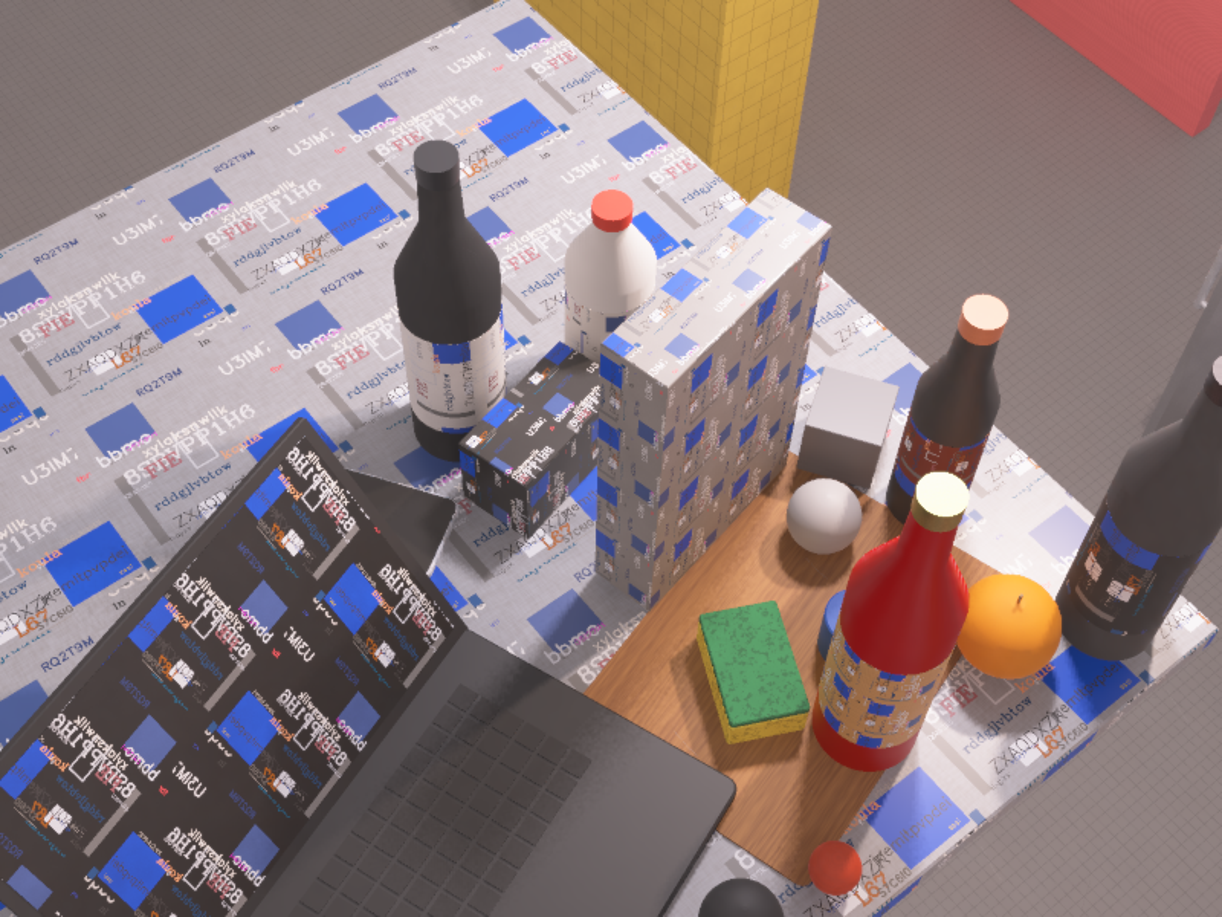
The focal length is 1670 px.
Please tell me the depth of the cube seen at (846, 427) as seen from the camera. roughly 1.265 meters
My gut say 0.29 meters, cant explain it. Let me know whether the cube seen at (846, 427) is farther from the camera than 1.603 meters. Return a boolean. false
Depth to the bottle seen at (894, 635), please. roughly 1.016 meters
